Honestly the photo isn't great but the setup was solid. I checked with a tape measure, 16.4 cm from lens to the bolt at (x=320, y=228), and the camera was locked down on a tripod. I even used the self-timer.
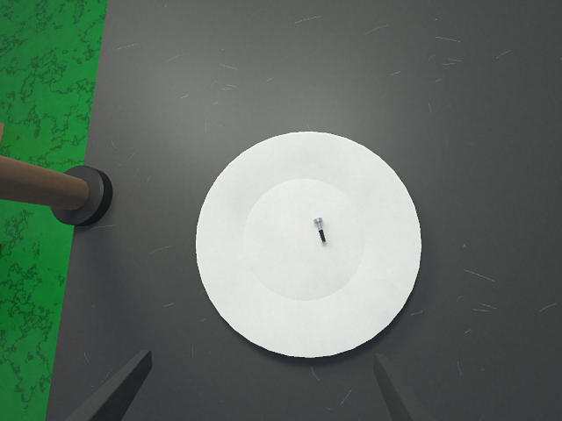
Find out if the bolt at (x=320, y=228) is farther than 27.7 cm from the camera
No
